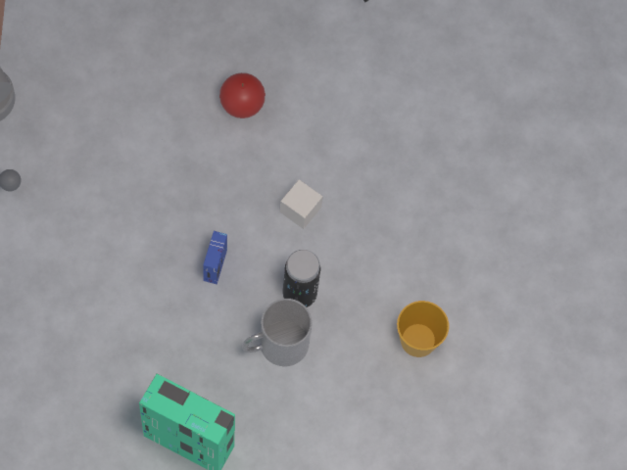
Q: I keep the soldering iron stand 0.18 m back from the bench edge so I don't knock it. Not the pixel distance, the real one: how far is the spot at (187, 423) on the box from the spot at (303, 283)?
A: approximately 0.34 m
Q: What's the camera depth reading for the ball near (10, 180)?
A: approximately 3.25 m
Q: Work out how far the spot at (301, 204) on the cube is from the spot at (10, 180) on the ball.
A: approximately 0.52 m
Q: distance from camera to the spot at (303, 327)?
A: approximately 3.19 m
